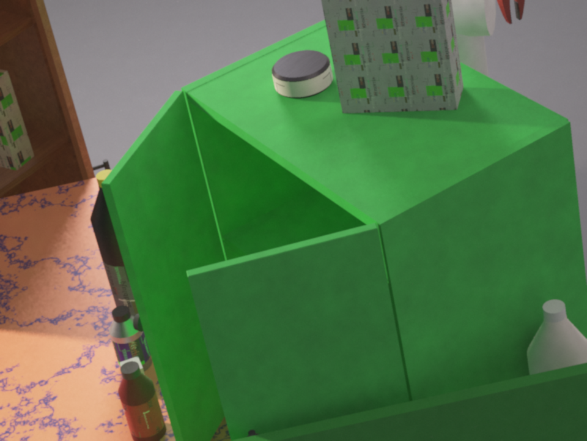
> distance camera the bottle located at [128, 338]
2.78 m
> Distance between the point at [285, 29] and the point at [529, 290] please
2.99 m
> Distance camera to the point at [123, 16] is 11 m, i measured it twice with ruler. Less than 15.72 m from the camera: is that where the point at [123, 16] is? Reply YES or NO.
YES
